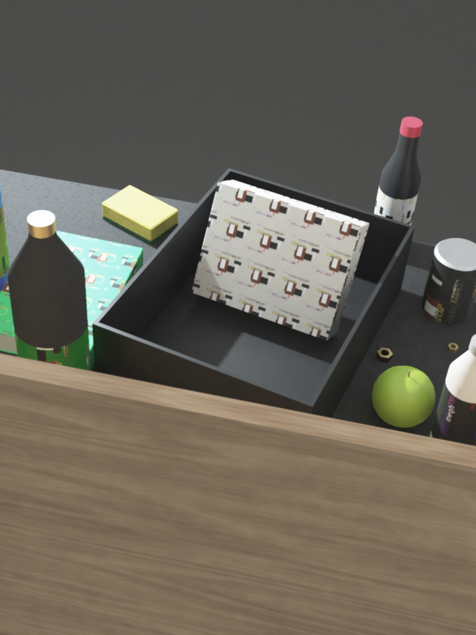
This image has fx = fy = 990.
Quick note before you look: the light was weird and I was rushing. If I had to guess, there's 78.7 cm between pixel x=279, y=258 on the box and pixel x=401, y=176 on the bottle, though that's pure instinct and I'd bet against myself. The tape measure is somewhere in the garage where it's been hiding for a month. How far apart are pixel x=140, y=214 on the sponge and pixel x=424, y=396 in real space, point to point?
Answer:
56 cm
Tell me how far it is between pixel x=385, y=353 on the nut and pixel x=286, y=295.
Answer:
It's about 16.5 cm.
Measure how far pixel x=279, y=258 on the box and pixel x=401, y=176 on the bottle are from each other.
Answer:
They're about 24.4 cm apart.
